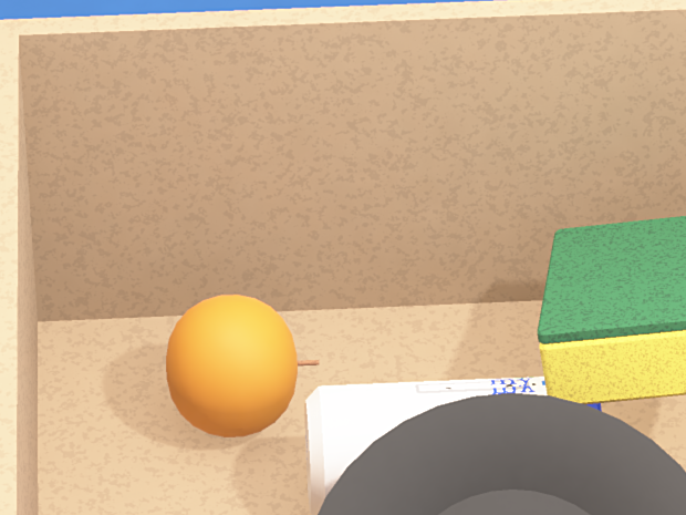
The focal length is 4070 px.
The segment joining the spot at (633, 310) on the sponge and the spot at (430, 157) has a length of 16 centimetres.
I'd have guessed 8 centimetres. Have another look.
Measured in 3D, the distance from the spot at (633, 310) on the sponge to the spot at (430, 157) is 16 centimetres.
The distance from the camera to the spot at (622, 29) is 185 centimetres.
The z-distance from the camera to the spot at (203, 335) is 184 centimetres.
